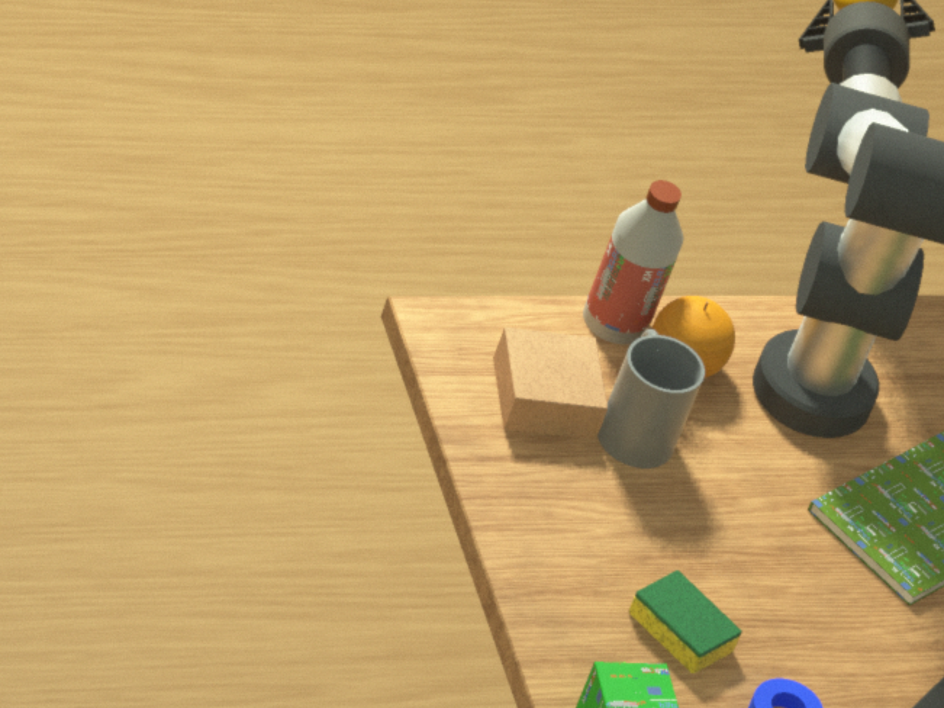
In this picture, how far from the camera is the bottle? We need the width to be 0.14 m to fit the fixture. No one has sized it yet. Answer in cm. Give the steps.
Actual size ≈ 6.4 cm
Opposite edges: (606, 248), (671, 274)
Apparent size = √((671 − 606)² + (274 − 248)²) = 70 px
Focal length ≈ 5200 px
Depth = focal length × actual size ÷ apparent size = 5200 × 6.4 ÷ 70 = 475.4 cm
